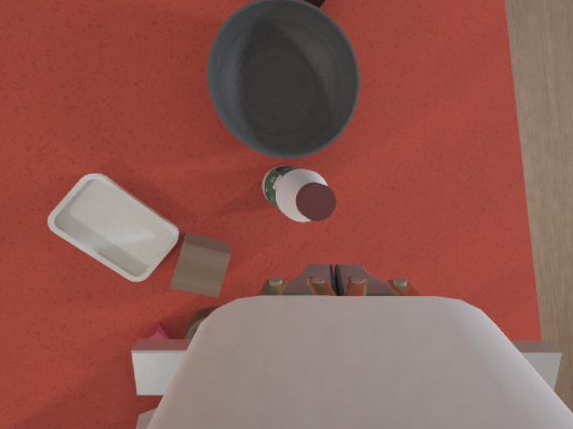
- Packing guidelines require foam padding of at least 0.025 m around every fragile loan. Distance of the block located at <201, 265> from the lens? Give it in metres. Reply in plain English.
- Its depth is about 0.356 m.
